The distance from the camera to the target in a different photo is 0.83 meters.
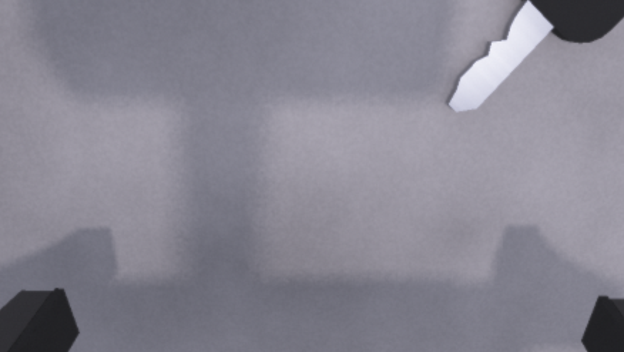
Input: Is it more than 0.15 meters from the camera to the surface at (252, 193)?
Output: no
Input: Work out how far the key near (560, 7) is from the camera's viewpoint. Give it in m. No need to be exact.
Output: The camera is 0.09 meters from the key near (560, 7).
